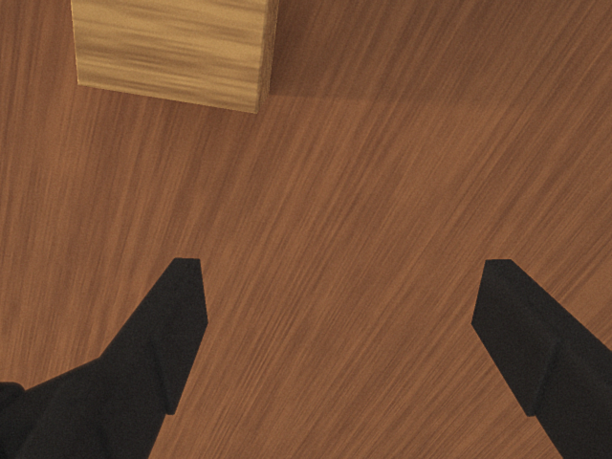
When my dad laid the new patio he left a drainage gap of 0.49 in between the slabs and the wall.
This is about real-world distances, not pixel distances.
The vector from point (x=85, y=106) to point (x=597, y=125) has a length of 10 in.
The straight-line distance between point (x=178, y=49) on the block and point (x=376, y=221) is 5 in.
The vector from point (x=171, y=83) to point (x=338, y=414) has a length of 10 in.
